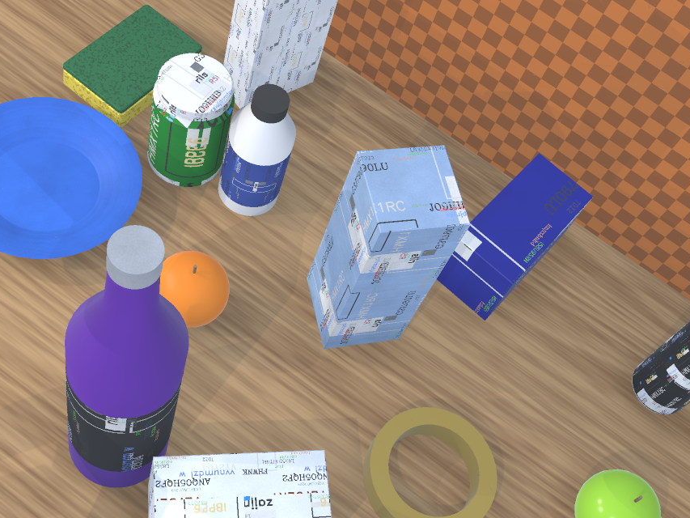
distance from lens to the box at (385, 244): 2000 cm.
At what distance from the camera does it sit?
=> I think there's been a mix-up: it looks like 71.9 cm, not 2000 cm.
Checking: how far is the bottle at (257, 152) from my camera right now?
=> Roughly 83.6 cm from the viewpoint.
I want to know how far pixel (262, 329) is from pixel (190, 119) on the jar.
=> My estimate is 18.7 cm.
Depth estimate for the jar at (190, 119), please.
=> The depth is 83 cm.
